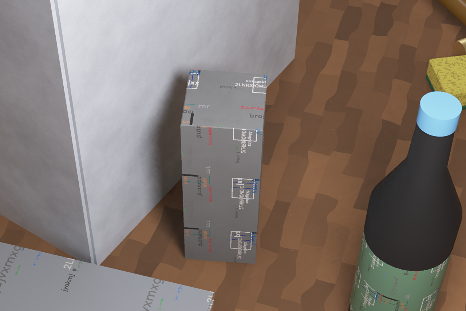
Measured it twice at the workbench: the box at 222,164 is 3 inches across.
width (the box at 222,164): 3 inches
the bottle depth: 30 inches
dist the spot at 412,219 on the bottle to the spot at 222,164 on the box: 8 inches
